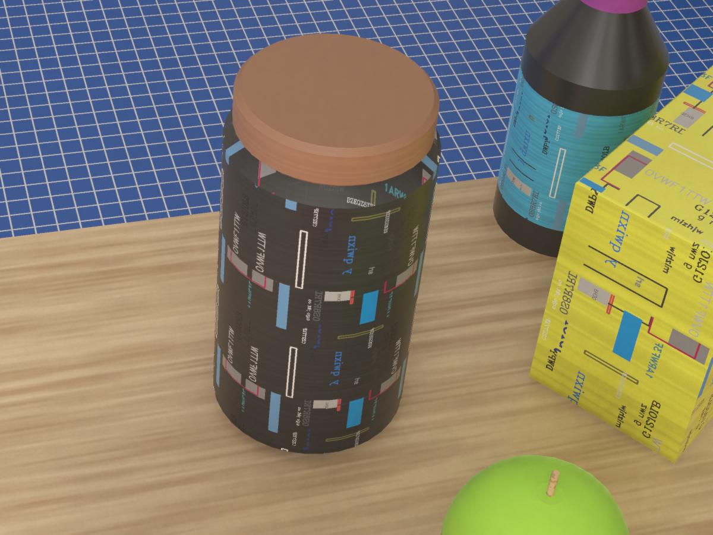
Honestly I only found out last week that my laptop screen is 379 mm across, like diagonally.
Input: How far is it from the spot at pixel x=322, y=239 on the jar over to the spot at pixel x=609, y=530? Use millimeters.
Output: 129 mm
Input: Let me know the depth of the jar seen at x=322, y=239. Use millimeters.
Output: 478 mm
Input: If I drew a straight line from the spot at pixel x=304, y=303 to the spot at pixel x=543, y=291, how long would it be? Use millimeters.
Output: 166 mm
